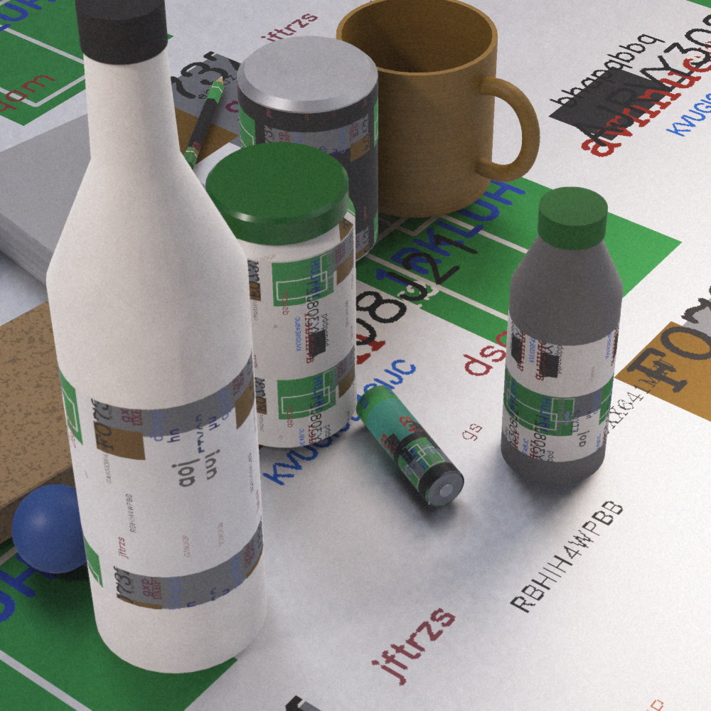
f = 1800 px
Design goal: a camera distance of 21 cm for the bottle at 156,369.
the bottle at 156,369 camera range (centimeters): 66.1
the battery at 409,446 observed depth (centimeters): 84.9
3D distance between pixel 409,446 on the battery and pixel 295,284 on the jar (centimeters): 10
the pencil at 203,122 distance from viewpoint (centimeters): 109.1
